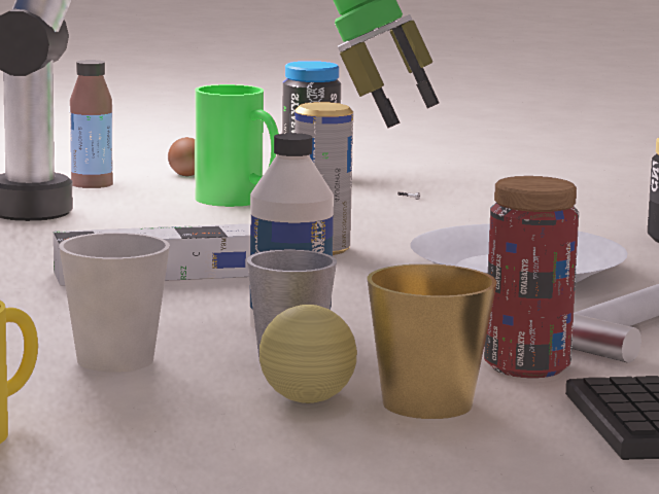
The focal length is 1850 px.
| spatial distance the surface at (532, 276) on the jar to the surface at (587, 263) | 0.34 m |
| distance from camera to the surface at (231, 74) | 2.76 m |
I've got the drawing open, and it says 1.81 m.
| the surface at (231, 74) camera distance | 1.81 m |
